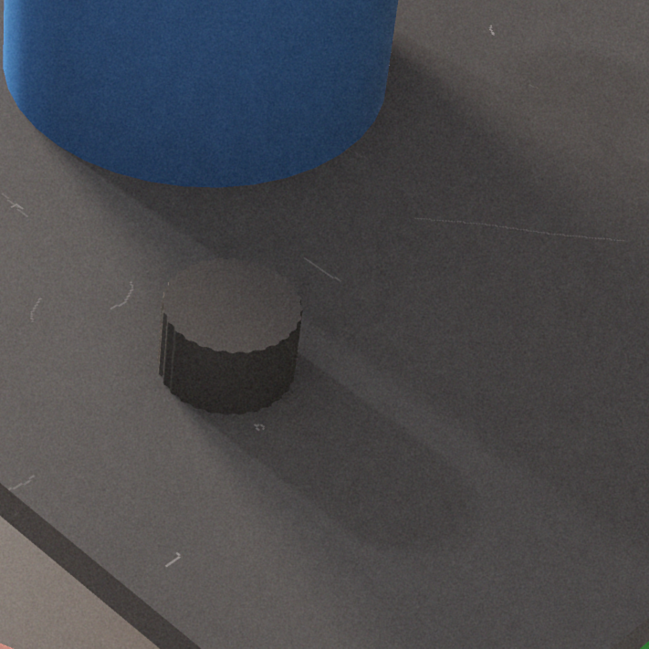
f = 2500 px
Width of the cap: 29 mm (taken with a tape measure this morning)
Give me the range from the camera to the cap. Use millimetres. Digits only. 518
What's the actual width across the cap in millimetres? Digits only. 29
